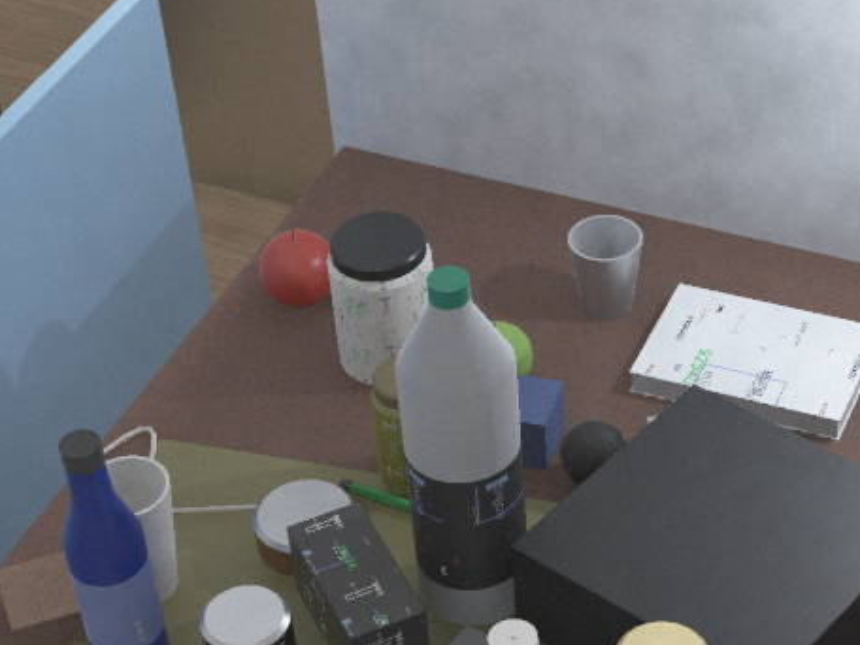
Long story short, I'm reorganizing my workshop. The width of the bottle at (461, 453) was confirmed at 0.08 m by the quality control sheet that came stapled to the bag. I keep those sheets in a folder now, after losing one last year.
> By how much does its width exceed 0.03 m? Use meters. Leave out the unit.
0.05
